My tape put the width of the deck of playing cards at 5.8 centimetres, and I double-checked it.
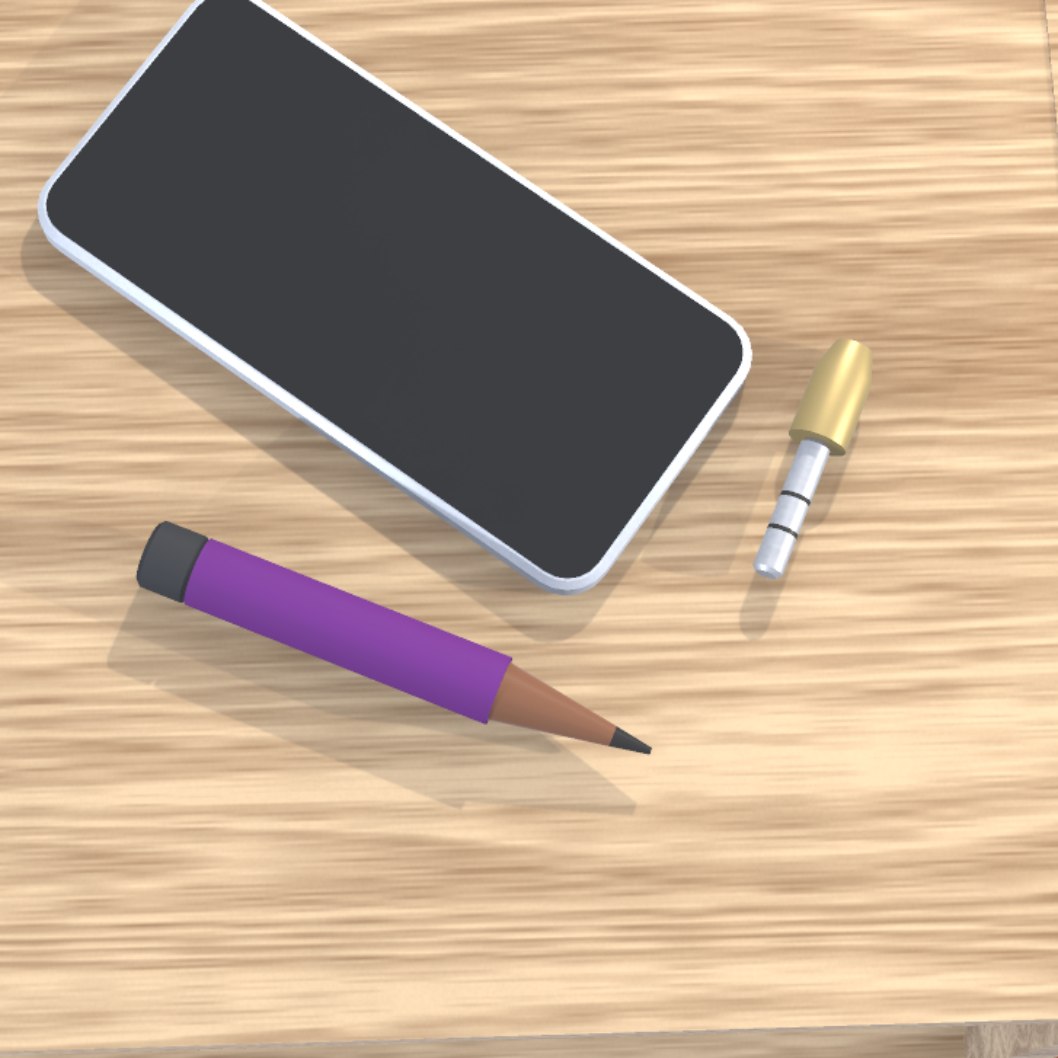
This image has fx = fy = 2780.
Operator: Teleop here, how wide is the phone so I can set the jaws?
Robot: 6.9 centimetres.
